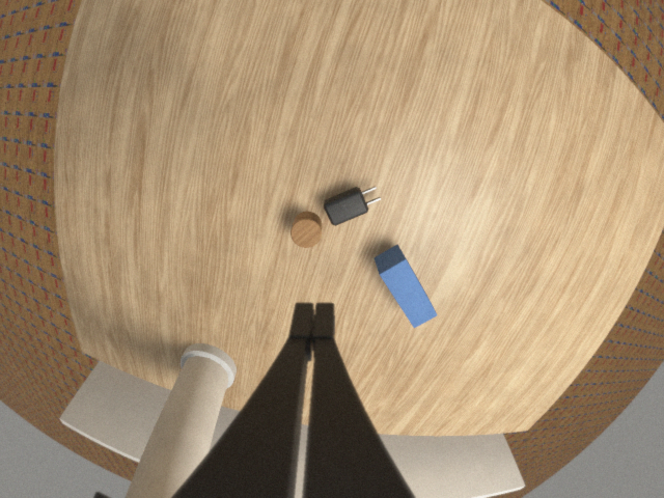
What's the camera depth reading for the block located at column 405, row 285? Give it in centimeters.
The block located at column 405, row 285 sits about 32 centimetres away.

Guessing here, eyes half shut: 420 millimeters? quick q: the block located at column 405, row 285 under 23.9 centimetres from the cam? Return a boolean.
false

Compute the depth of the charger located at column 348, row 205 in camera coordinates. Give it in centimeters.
30.1 centimetres or so.

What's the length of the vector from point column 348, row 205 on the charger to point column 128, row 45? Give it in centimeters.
They're about 33 centimetres apart.

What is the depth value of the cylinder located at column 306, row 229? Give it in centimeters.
It's roughly 30.6 centimetres from the lens.

